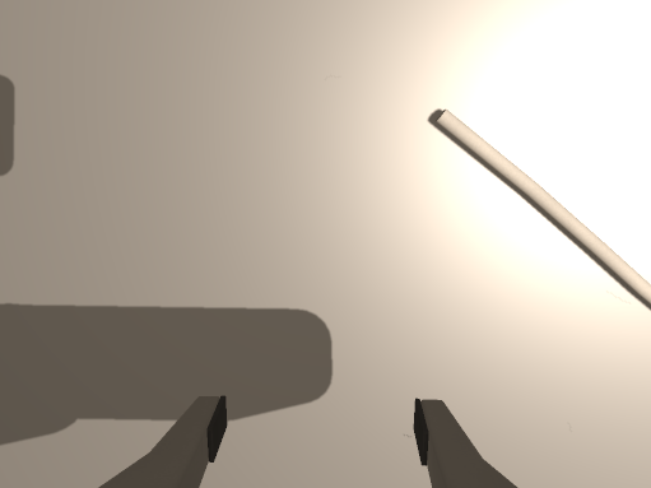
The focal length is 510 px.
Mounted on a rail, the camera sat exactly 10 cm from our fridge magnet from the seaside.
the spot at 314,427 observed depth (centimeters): 22
